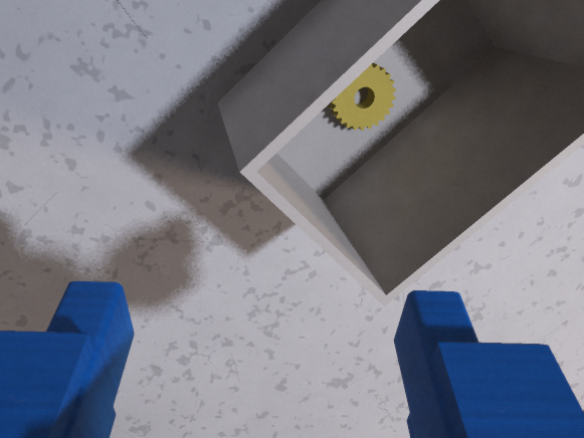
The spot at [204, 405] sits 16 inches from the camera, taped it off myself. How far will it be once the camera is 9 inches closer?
7 inches

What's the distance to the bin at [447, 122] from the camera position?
~12 inches

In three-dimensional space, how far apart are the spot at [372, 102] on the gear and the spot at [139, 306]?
~9 inches

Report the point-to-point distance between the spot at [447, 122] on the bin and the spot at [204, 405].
~12 inches

